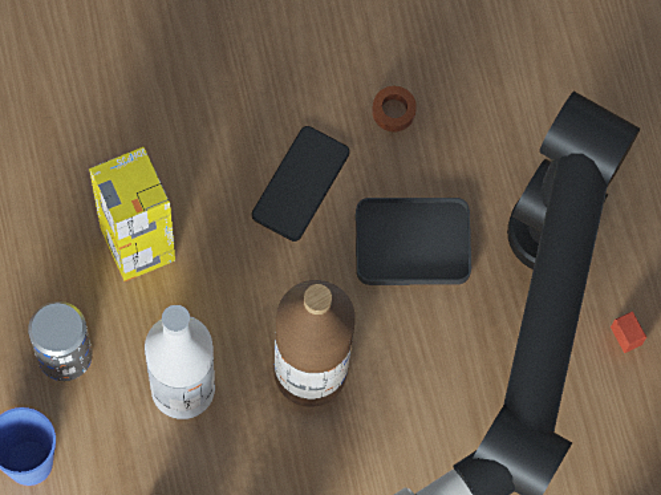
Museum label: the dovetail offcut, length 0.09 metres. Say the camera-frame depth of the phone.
Approx. 2.91 metres
